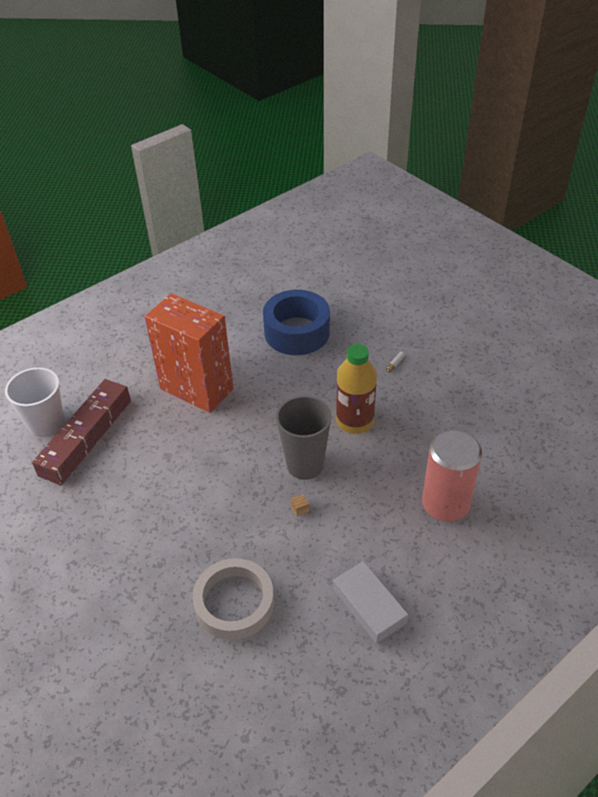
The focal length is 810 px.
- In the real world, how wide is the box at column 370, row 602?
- around 5.2 cm
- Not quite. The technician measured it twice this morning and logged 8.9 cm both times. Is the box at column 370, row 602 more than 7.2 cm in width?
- yep
